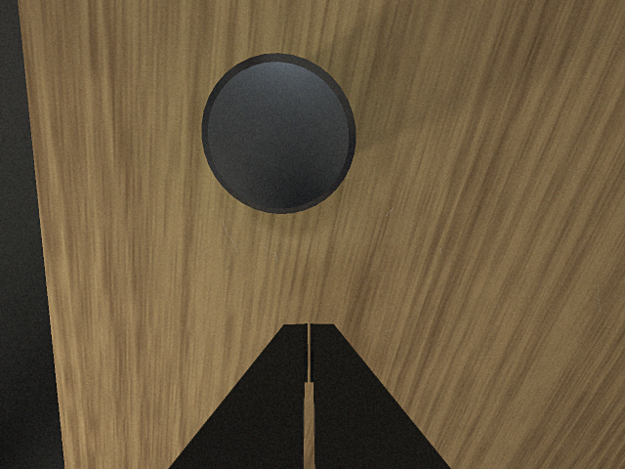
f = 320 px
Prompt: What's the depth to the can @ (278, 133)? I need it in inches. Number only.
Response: 5.9

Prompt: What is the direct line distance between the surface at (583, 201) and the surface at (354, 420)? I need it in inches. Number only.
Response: 12.3

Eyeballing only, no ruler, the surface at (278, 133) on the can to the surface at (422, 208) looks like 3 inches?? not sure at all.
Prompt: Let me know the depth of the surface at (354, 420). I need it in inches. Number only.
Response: 3

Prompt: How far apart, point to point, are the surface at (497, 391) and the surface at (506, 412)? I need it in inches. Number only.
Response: 1.4

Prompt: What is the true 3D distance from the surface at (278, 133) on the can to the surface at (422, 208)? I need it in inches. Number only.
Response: 6.8

